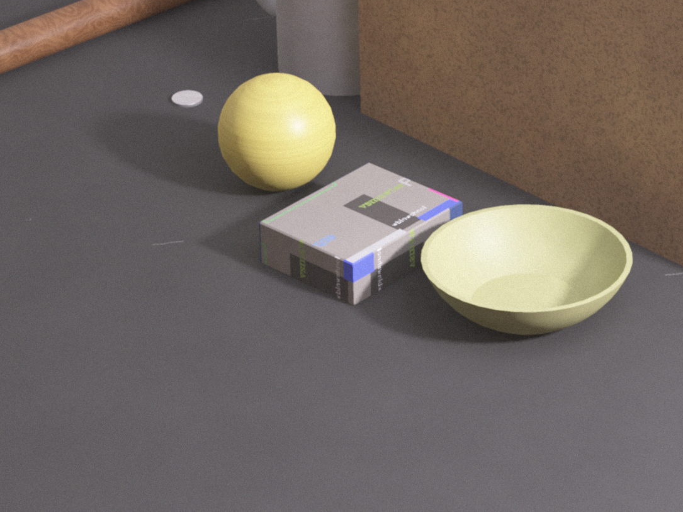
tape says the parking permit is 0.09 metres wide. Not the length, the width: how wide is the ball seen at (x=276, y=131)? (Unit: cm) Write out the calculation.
Distance from the camera ≈ 173.7 cm
Endpoints: (235, 90), (318, 173)
Apparent size = √((318 − 235)² + (173 − 90)²) = 117 px
Focal length ≈ 3090 px
Physical size = distance from the camera × apparent size ÷ focal length = 173.7 × 117 ÷ 3090 = 6.6 cm
